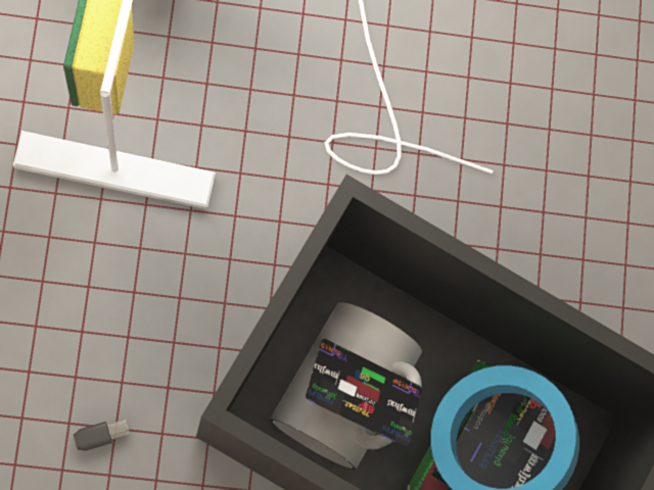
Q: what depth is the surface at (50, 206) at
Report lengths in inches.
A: 45.9 in.
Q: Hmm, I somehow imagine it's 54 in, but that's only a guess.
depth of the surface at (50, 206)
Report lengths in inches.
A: 45.9 in.
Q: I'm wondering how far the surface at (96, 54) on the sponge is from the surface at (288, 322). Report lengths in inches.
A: 11.4 in.
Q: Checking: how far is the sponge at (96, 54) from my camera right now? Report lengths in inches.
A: 39.1 in.
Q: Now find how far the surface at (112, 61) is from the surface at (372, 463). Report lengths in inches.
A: 15.3 in.
